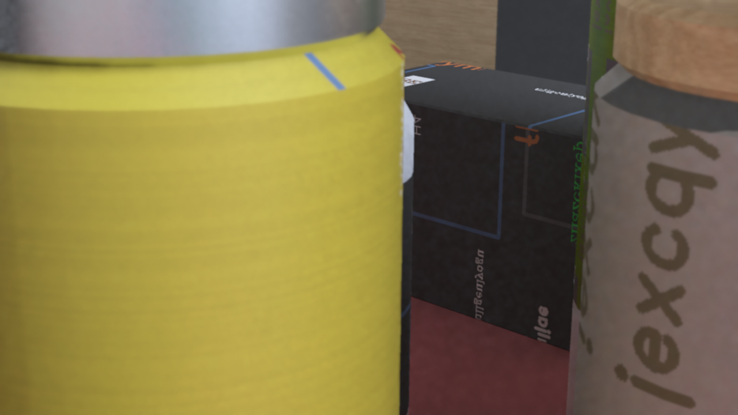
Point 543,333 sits 41.4 cm from the camera.
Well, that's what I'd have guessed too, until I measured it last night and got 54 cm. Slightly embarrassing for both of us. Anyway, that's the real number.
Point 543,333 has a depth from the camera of 54 cm.
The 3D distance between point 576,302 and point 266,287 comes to 22.6 cm.
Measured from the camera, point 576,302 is 44.7 cm away.
